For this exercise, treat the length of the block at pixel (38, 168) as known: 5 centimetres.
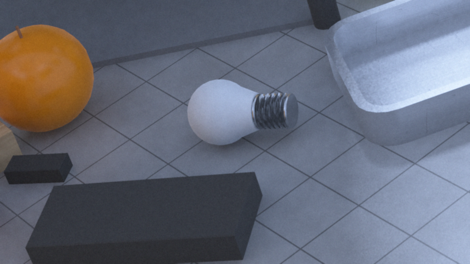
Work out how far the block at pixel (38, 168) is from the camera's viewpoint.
approx. 114 centimetres
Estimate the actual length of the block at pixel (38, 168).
5 centimetres
